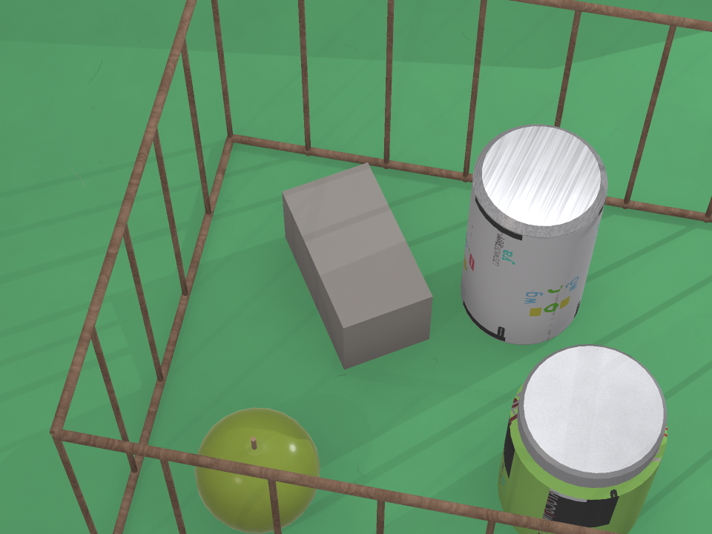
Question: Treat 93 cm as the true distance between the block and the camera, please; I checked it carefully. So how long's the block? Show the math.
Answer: Distance from the camera = 93.0 cm (as stated)
Endpoints: (320, 179), (396, 350)
Span in pixels = √((396 - 320)² + (350 - 179)²) = 187 px
Focal length ≈ 1660 px
Real span = distance from the camera × span in pixels / focal length = 93.0 × 187 / 1660 = 10.5 cm
